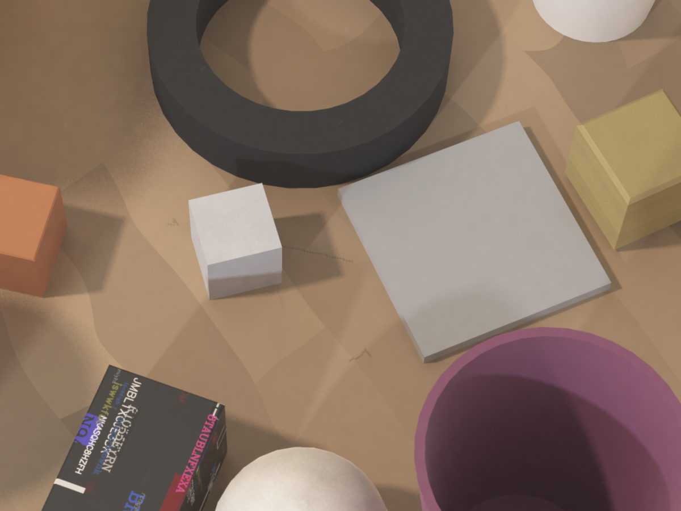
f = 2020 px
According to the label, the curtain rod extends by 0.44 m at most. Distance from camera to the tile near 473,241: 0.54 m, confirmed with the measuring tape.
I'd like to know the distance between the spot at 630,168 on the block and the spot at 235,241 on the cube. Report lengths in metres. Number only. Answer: 0.104
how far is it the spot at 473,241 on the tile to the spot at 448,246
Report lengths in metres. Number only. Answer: 0.007
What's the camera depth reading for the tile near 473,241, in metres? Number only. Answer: 0.54
